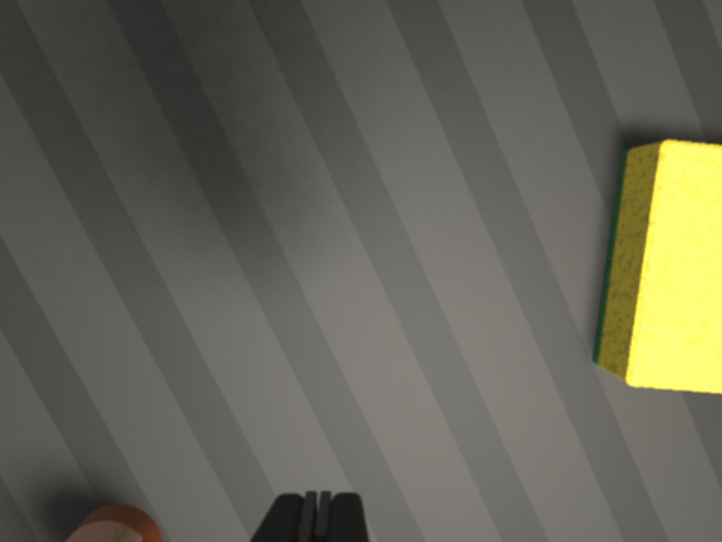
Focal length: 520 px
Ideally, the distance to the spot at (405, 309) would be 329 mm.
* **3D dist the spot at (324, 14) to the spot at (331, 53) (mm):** 18
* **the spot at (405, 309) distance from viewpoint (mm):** 263
